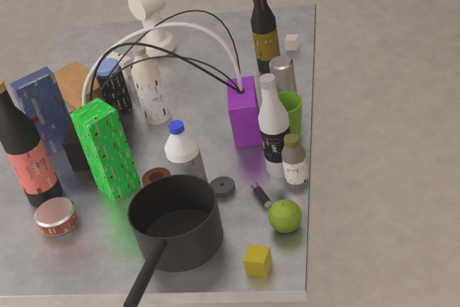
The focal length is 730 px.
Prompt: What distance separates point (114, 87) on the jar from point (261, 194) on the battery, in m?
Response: approx 0.48 m

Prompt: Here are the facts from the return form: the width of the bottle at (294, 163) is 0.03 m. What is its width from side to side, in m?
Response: That's given as 0.03 m.

